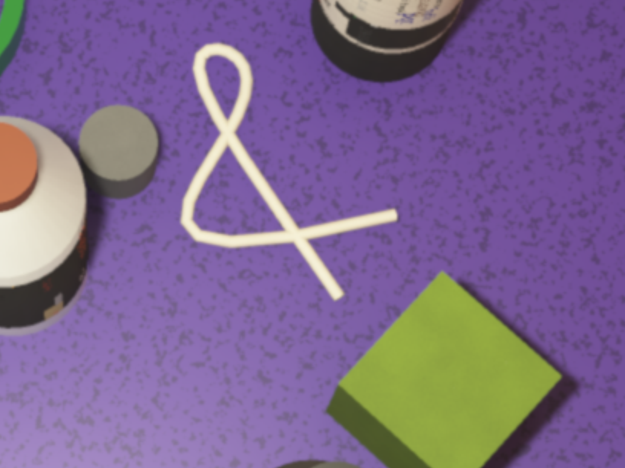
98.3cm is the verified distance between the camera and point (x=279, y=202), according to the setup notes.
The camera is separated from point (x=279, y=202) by 98.3cm.
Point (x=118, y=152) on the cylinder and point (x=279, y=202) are 7.3cm apart.
